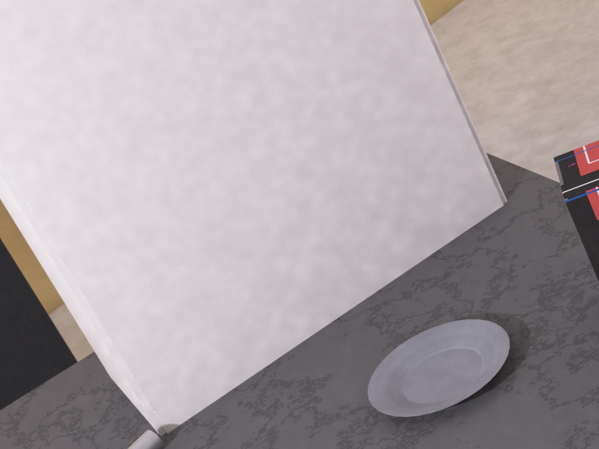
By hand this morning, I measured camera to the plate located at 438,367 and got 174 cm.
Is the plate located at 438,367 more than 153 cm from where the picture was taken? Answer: Yes
